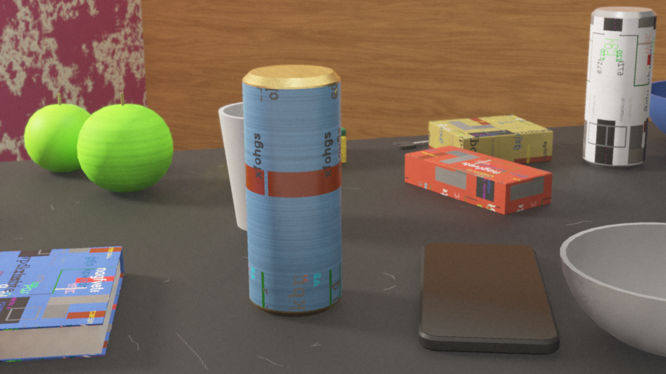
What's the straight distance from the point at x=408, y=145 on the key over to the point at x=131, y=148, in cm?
28.3cm
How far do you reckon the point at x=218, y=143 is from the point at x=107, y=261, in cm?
415.4cm
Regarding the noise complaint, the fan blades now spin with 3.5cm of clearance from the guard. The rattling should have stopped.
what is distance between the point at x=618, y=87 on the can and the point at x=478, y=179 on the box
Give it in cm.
17.3cm
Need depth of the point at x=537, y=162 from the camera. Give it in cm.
87.6cm
